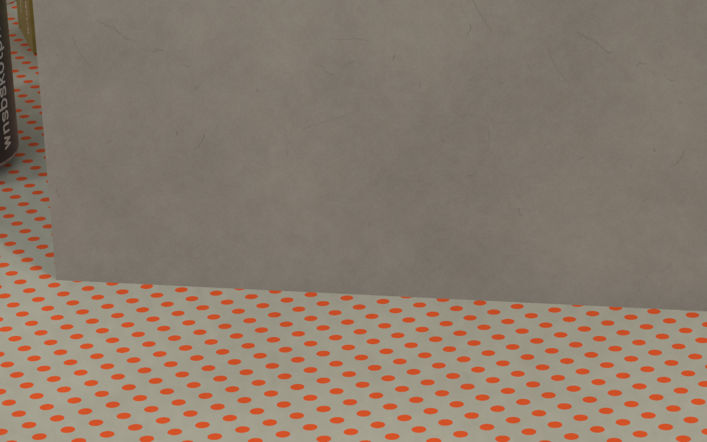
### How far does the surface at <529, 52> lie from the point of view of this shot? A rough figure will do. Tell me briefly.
In camera coordinates, the surface at <529, 52> has a depth of 69 cm.

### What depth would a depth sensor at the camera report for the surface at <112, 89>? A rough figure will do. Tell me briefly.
The camera sees the surface at <112, 89> at a depth of 72 cm.

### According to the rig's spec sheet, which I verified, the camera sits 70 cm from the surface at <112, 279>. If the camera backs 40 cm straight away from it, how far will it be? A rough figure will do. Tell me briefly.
Going by the figure you gave, it's 110 cm.

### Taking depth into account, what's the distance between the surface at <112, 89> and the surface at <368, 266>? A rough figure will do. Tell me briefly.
Measured in 3D, the distance from the surface at <112, 89> to the surface at <368, 266> is 9 cm.

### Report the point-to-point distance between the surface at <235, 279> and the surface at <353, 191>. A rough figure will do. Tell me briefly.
Straight-line distance, the surface at <235, 279> to the surface at <353, 191>: 5 cm.

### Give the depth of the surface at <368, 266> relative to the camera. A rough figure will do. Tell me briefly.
Measured from the camera, the surface at <368, 266> is 68 cm away.

